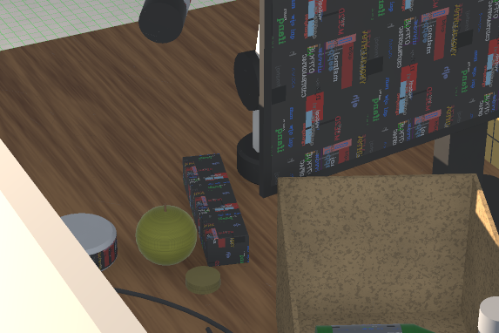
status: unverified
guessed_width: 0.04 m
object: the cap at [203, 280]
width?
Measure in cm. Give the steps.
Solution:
Distance from the camera ≈ 148.1 cm
Opposite edges: (185, 280), (219, 280)
Span in the image = 219 − 185 = 34 px
Focal length ≈ 1360 px
Actual span = distance from the camera × span in the image / focal length = 148.1 × 34 / 1360 = 3.7 cm
